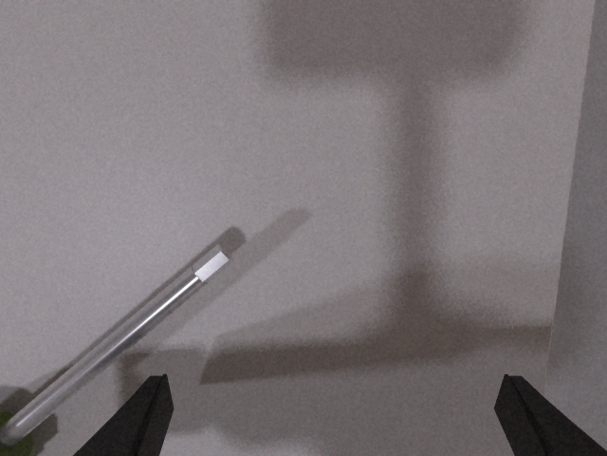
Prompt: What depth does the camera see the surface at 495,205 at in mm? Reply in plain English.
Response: The surface at 495,205 is at a depth of 143 millimeters.

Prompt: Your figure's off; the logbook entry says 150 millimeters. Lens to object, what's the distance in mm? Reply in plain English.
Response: The surface at 495,205 sits 150 millimeters from the camera.

